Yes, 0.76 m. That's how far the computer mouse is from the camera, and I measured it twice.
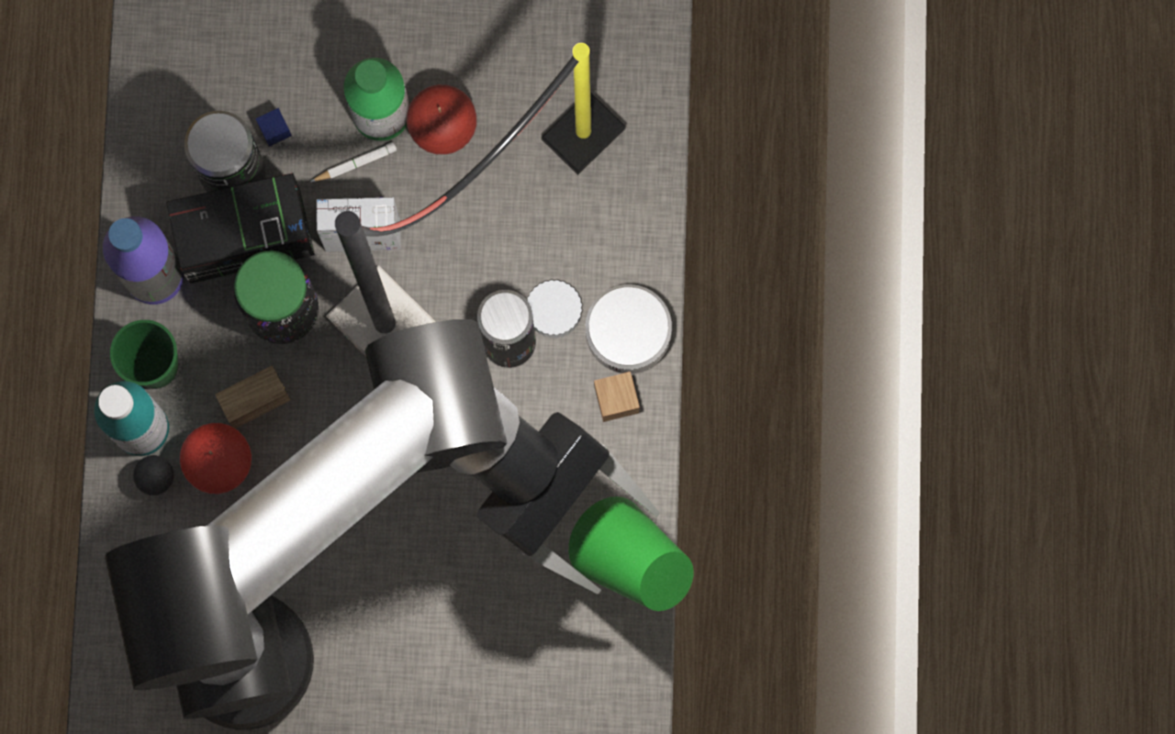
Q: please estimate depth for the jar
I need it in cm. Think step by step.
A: Physical size ≈ 7.2 cm
Opposite edges: (242, 314), (310, 280)
Size in pixels = sqrt((310 - 242)^2 + (314 - 280)^2) = 76 px
Focal length ≈ 3000 px
Depth = focal length * physical size / size in pixels = 3000 * 7.2 / 76 = 284.2 cm
